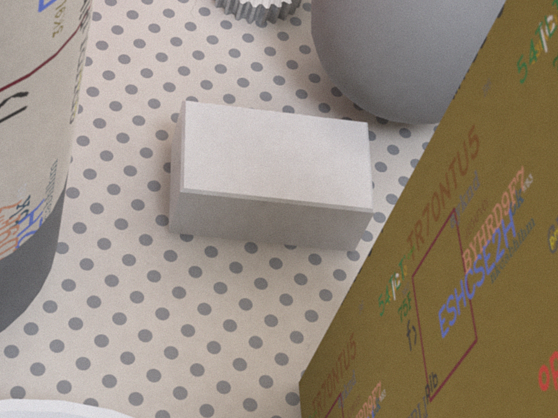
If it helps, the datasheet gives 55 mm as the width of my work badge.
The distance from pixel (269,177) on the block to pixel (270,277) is 30 mm.
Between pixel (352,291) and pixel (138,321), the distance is 73 mm.
